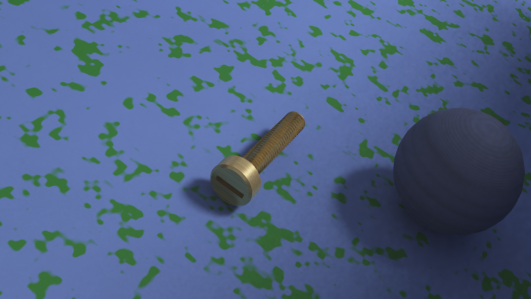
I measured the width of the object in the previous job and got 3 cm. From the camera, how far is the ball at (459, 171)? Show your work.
Real size ≈ 4.1 cm
Opposite edges: (393, 161), (523, 181)
Apparent size = sqrt((523 - 393)^2 + (181 - 161)^2) = 132 px
Focal length ≈ 740 px
Distance = focal length * real size / apparent size = 740 * 4.1 / 132 = 23.0 cm
